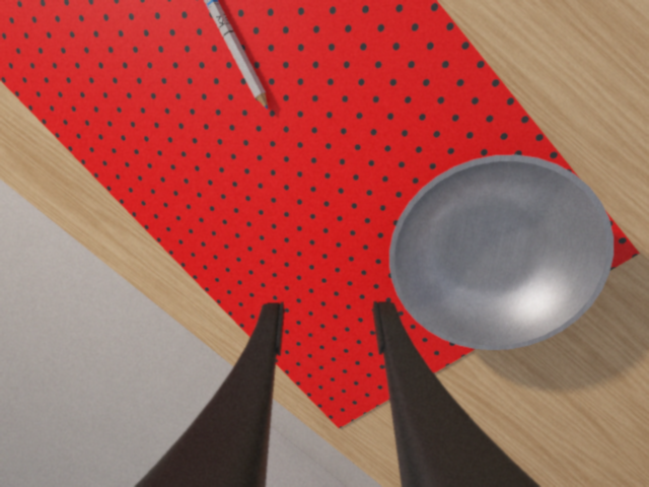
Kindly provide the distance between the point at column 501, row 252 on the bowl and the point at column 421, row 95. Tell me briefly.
Around 104 millimetres, point to point.
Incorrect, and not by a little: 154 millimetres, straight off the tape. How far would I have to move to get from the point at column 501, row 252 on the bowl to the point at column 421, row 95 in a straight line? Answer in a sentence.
The answer is 154 millimetres.
